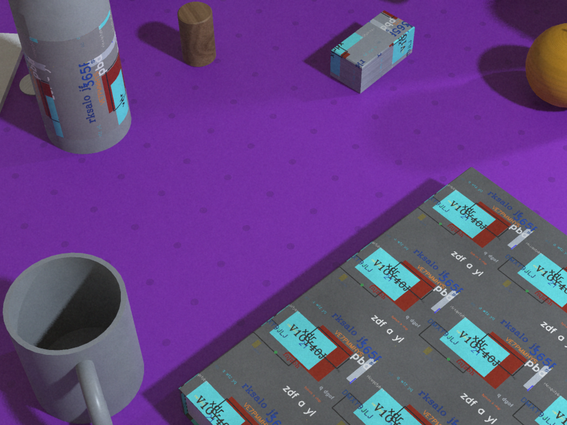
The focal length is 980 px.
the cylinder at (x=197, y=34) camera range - 0.74 m
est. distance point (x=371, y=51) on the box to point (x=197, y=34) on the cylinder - 0.13 m
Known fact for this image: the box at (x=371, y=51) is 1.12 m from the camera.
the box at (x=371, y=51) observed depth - 1.12 m
